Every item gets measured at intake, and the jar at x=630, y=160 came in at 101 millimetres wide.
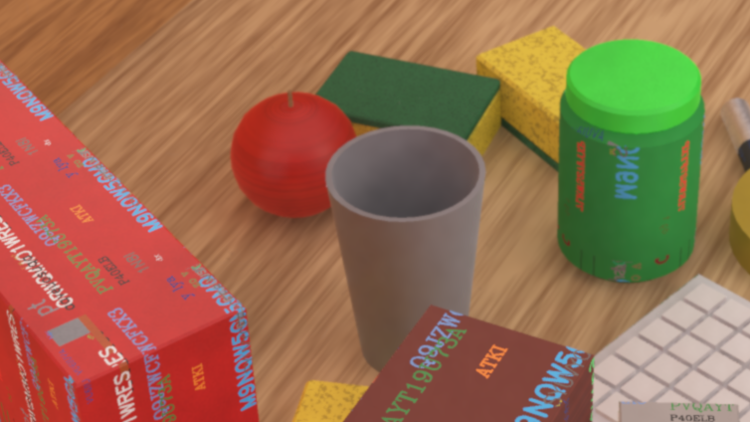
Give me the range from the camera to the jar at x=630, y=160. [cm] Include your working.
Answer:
Actual span = 10.1 cm (from the question)
Edge pixels: (559, 155), (700, 166)
Apparent span = sqrt((700 - 559)^2 + (166 - 155)^2) = 141 px
Focal length: about 1810 px
Distance from the camera = focal length * actual span / apparent span = 1810 * 10.1 / 141 = 129.7 cm
